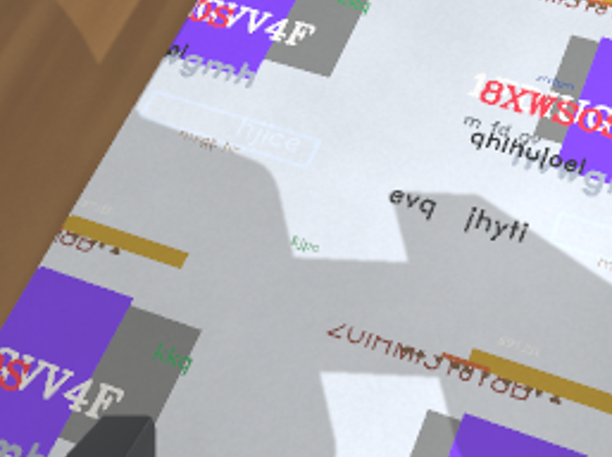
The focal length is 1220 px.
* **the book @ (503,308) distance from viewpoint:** 188 mm
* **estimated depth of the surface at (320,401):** 184 mm
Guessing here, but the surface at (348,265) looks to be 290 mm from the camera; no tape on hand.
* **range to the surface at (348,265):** 194 mm
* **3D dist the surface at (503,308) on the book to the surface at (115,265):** 62 mm
